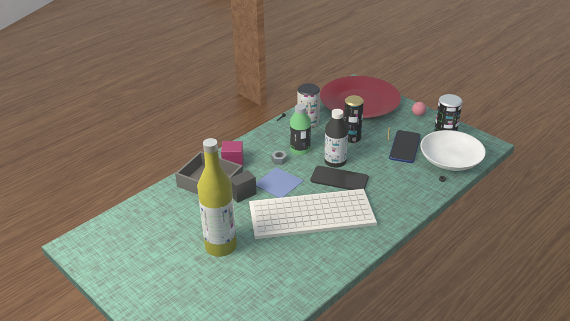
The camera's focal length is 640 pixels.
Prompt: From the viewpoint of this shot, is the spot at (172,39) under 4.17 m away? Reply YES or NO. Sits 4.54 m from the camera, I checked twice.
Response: NO.

